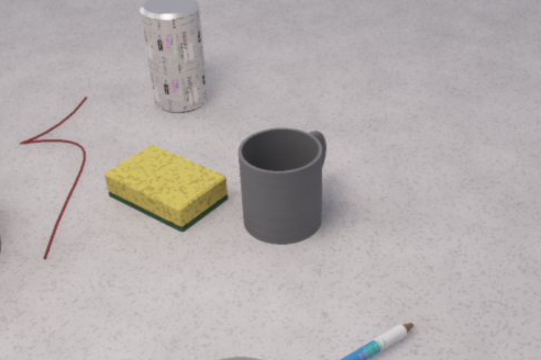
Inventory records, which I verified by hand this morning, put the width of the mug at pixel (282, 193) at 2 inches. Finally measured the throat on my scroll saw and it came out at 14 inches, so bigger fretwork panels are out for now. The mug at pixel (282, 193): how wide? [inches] 2 inches
